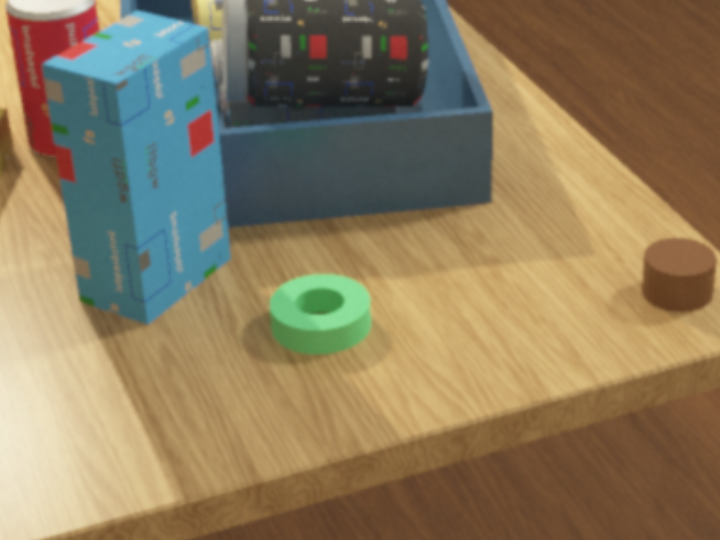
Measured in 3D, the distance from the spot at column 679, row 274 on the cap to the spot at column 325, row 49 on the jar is 0.3 m.
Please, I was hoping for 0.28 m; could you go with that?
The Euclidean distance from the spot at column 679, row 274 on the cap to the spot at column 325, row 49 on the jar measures 0.3 m.
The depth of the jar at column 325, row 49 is 1.15 m.
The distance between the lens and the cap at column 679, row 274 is 1.04 m.
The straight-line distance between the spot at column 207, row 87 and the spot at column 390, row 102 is 0.18 m.
